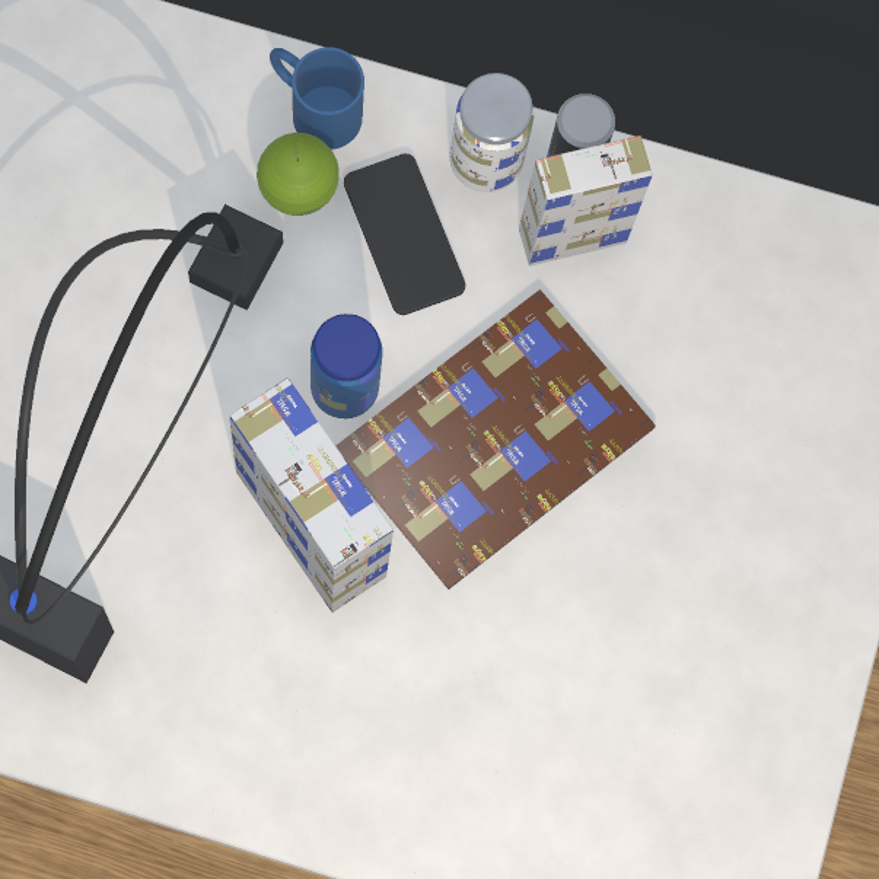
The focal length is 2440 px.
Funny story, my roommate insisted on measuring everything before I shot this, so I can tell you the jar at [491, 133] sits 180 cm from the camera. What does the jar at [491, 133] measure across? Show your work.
Depth ~ 180.0 cm (your figure)
Endpoints: (456, 124), (528, 141)
Size in pixels = sqrt((528 - 456)**2 + (141 - 124)**2) = 74 px
Real size = depth * size in pixels / focal length = 180.0 * 74 / 2440 = 5.5 cm
